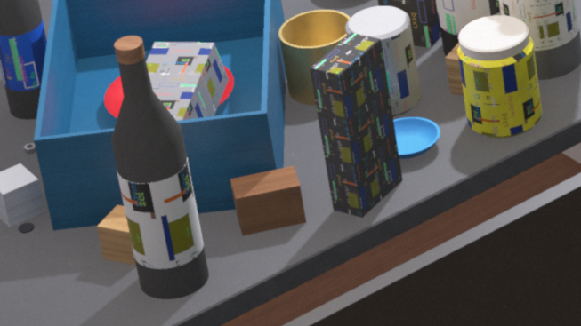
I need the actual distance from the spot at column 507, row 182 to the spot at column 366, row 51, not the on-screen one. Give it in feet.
4.2 feet.
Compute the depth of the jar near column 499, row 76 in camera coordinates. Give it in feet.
13.7 feet.
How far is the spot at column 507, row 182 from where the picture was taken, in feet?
17.4 feet.
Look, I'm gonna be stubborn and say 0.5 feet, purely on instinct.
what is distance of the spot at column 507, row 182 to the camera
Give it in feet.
17.4 feet.
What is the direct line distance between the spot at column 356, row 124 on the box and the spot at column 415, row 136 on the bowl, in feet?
0.6 feet.
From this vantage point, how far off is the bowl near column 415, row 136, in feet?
13.9 feet.
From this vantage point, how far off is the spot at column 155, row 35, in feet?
14.7 feet.
